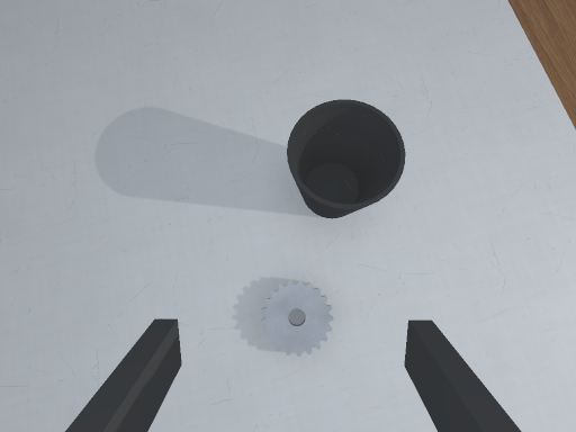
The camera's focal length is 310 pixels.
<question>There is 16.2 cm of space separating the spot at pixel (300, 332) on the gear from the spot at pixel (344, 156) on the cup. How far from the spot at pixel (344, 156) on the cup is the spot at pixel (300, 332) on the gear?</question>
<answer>16.2 cm</answer>
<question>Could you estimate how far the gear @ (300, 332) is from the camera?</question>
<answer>approximately 26.3 cm</answer>
